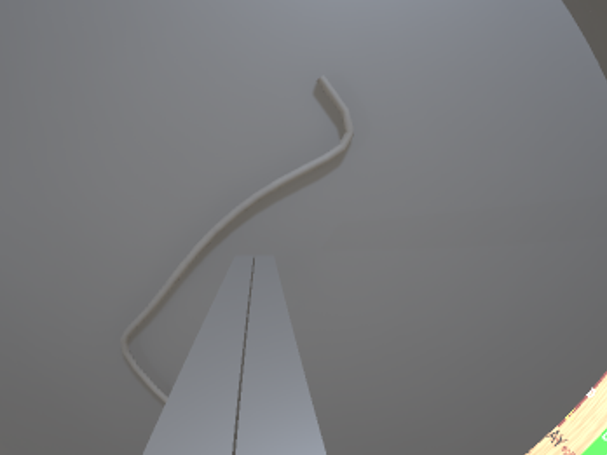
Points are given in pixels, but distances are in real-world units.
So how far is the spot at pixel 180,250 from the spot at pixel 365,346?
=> 0.109 m
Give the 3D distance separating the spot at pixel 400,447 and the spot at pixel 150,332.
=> 0.193 m
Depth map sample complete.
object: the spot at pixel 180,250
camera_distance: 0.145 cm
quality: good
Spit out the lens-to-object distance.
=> It looks closer to 0.145 m, so I'd double-check that 0.145 cm.
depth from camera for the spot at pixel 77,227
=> 0.137 m
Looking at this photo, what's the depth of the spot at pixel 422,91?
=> 0.137 m
